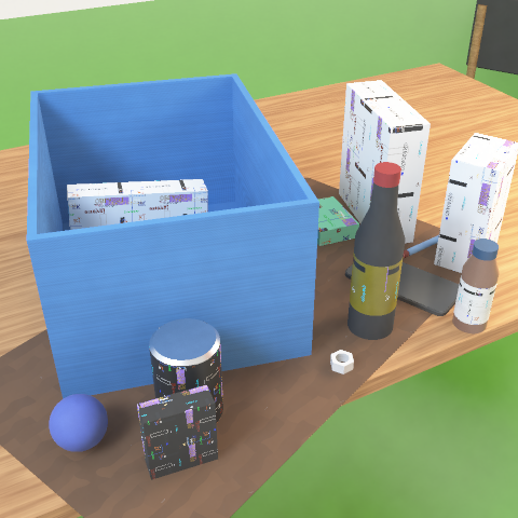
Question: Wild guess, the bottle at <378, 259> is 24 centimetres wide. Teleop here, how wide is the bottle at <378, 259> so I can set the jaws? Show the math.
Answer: Depth ~ 83.9 cm
Edges: (354, 248), (403, 253)
Apparent size = sqrt((403 - 354)**2 + (253 - 248)**2) = 49 px
Focal length ~ 700 px
Physical size = depth * apparent size / focal length = 83.9 * 49 / 700 = 5.9 cm
